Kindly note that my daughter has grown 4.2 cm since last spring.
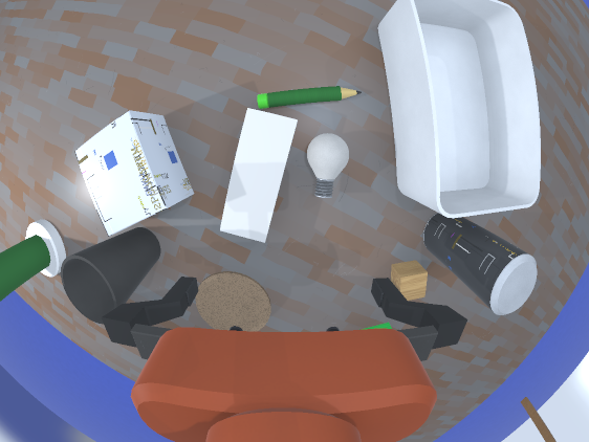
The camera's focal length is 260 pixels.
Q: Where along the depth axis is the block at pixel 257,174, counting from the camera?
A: 22.7 cm.
